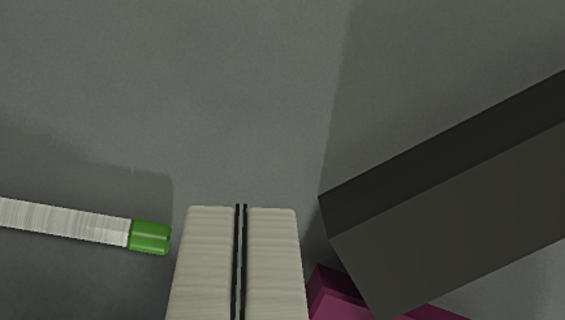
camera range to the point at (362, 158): 19.5 cm.
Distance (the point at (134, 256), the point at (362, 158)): 7.2 cm.
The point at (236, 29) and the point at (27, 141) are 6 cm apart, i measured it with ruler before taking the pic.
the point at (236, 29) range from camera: 16.6 cm.
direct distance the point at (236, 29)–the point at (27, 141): 6 cm.
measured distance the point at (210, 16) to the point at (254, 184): 4.5 cm.
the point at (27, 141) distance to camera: 17.3 cm.
